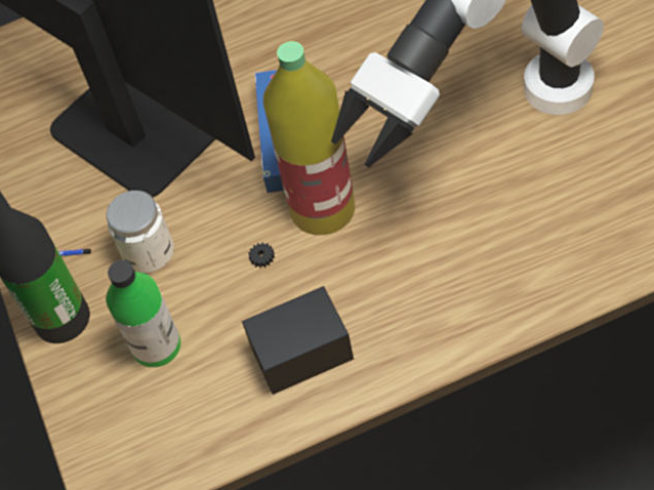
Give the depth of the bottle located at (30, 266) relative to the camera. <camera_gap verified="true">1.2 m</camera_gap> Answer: 1.2 m
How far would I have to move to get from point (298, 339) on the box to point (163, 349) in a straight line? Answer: 0.15 m
